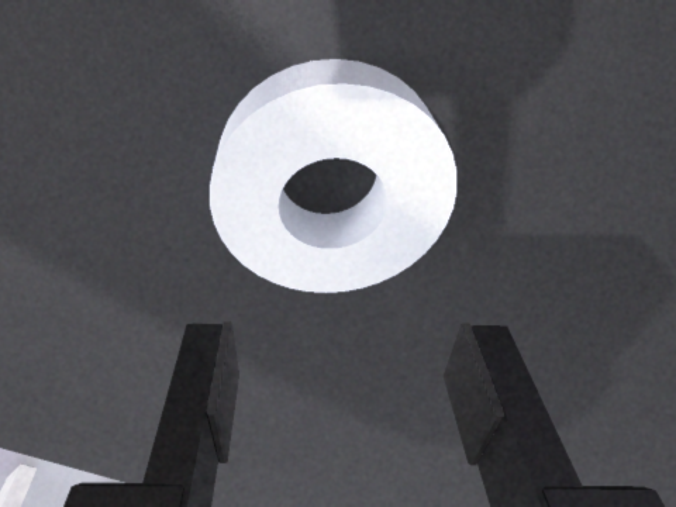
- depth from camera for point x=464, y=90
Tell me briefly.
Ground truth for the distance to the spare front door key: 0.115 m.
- Seen from the camera, point x=464, y=90 lies at a depth of 0.13 m.
